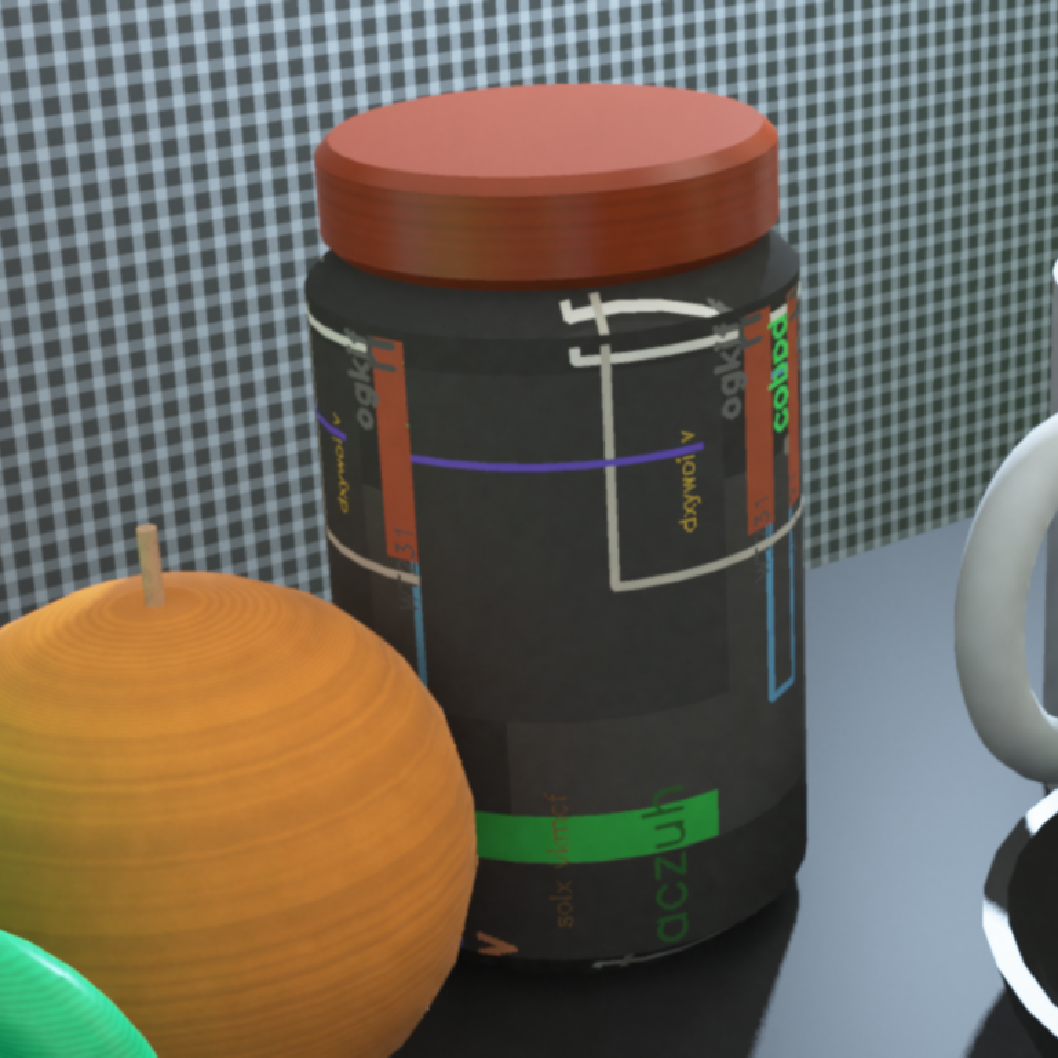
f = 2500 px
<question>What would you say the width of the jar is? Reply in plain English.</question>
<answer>6.7 cm wide.</answer>
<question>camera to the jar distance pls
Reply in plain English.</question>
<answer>About 32.7 cm from the camera.</answer>
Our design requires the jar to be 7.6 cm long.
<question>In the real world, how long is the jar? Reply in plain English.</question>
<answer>12.9 cm.</answer>
